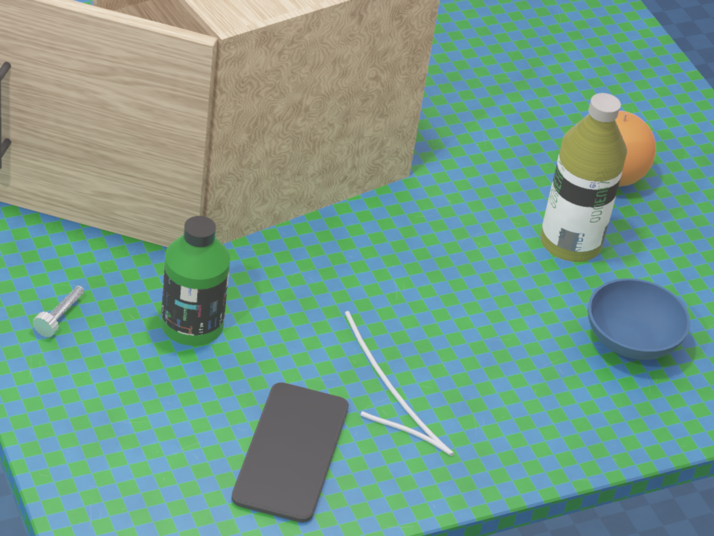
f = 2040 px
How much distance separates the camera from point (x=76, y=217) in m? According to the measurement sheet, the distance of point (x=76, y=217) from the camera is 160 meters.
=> It looks closer to 2.09 meters, so I'd double-check that 160 meters.
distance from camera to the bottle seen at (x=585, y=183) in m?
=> about 2.07 meters
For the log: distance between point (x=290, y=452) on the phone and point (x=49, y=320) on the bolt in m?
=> about 0.27 meters
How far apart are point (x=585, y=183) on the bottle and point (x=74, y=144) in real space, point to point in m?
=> about 0.52 meters
